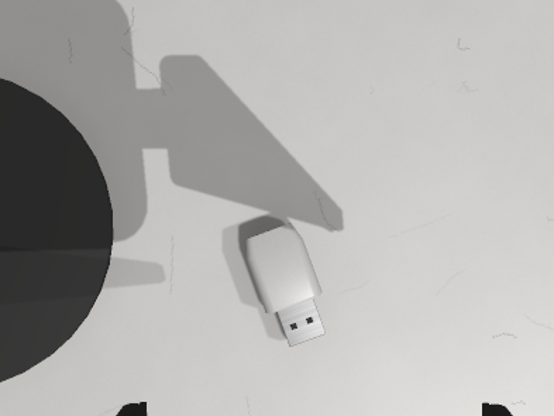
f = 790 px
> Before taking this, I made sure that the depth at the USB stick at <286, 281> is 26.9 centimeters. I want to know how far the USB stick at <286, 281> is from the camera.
26.9 centimeters, as you mentioned.
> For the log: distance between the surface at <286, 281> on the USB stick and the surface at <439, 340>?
5.9 centimeters
